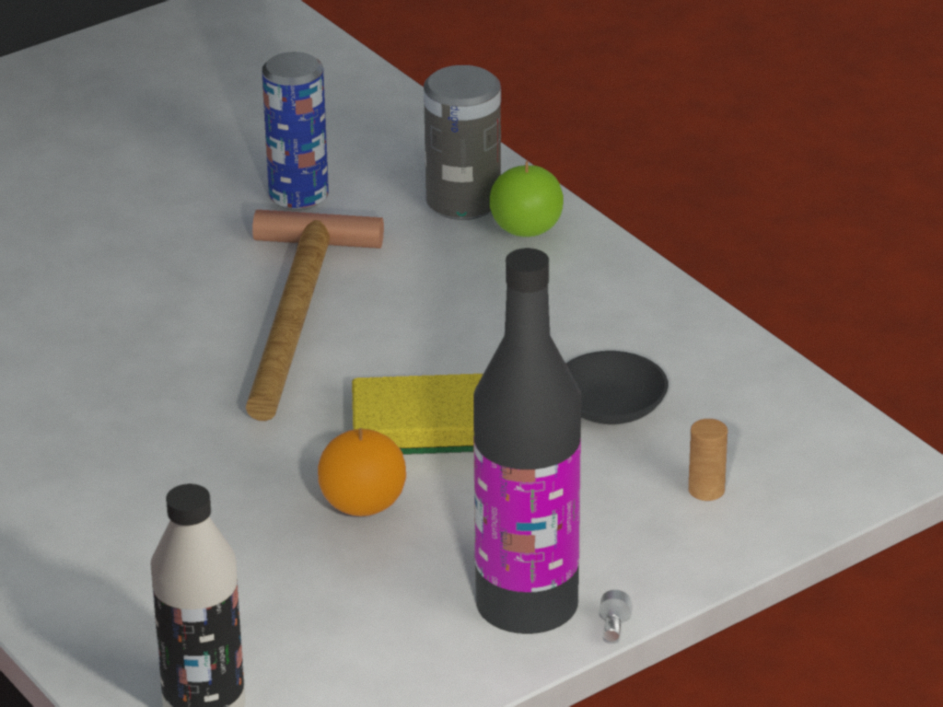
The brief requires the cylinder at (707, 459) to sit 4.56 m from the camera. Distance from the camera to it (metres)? 2.36 m
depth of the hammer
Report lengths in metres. 2.58 m
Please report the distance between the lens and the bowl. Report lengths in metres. 2.5 m
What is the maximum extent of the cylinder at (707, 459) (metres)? 0.06 m
